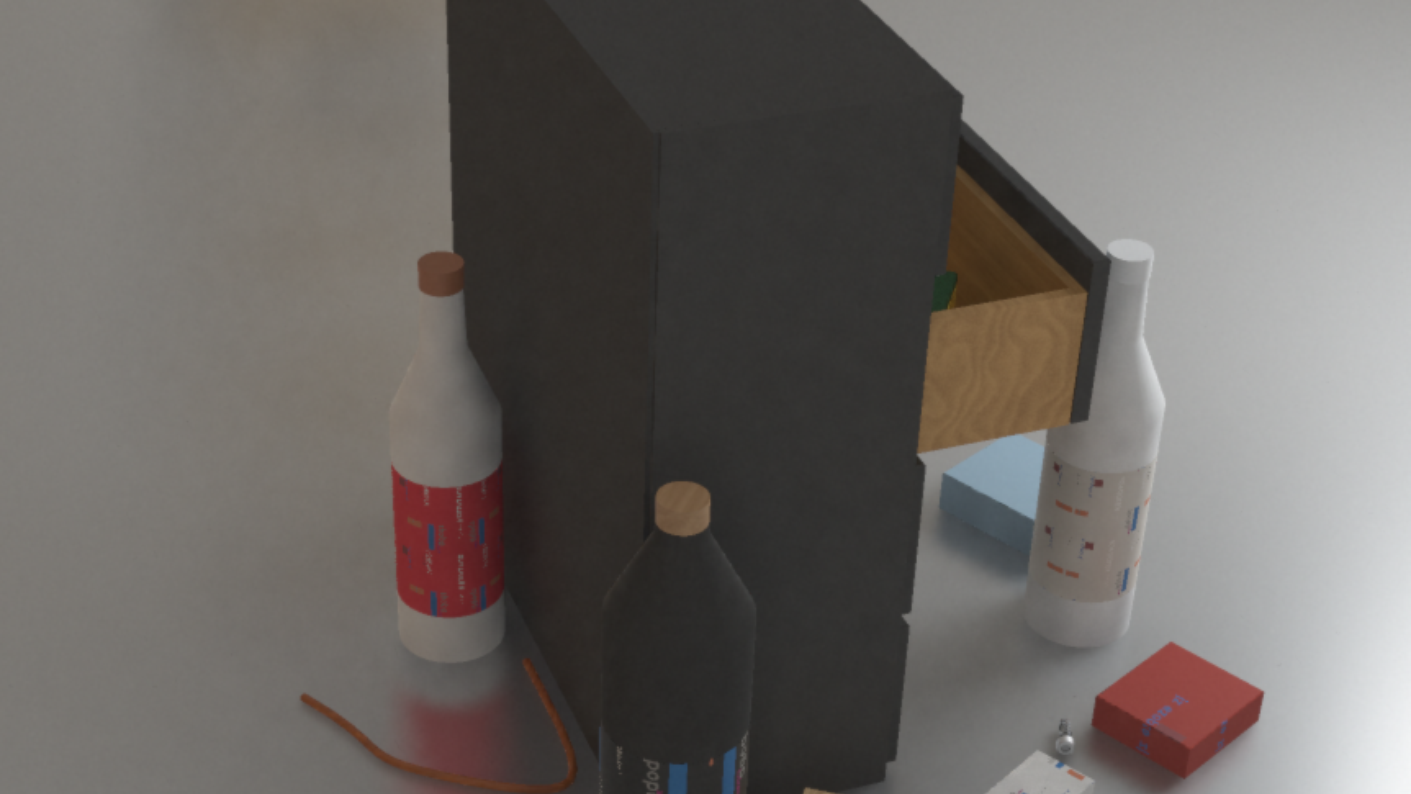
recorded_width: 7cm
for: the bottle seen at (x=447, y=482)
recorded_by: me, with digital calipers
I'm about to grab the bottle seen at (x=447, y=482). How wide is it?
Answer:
7cm
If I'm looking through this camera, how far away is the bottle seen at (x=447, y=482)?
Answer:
155cm
